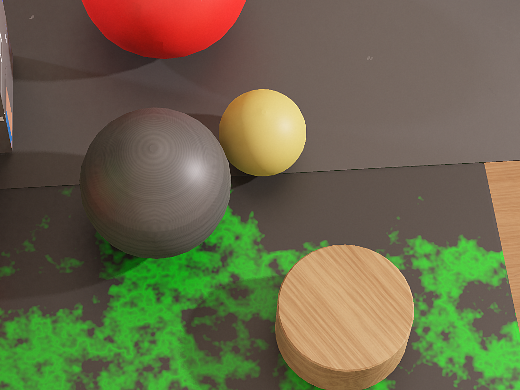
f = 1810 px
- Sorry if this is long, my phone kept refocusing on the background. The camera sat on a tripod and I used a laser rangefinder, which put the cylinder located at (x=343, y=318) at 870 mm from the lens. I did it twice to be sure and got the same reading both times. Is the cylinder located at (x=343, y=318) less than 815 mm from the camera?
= No.
